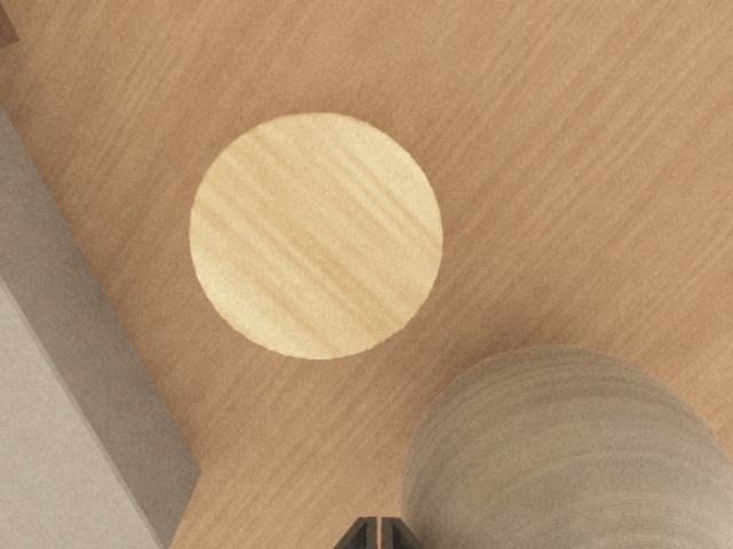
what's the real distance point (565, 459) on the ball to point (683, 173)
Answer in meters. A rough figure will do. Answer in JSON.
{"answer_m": 0.08}
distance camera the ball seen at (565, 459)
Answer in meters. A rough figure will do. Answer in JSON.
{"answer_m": 0.09}
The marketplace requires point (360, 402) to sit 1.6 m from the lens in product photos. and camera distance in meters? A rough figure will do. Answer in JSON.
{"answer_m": 0.14}
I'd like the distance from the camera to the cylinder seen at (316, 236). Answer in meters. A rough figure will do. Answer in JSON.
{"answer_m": 0.1}
